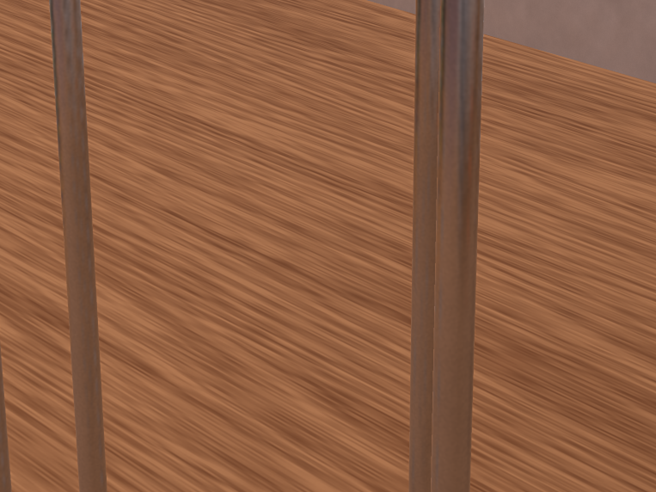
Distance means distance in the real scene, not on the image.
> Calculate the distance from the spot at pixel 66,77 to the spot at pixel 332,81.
I'd say 49.8 cm.
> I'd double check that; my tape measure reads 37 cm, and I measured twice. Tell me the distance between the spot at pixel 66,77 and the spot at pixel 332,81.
37 cm
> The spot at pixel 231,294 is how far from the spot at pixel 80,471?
16.1 cm
